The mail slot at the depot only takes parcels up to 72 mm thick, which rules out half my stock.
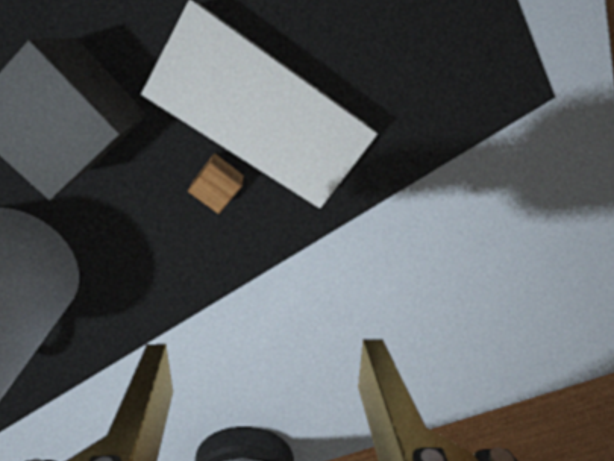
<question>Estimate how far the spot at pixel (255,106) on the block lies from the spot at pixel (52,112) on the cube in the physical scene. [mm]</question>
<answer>~98 mm</answer>
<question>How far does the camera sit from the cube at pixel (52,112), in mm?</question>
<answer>~189 mm</answer>
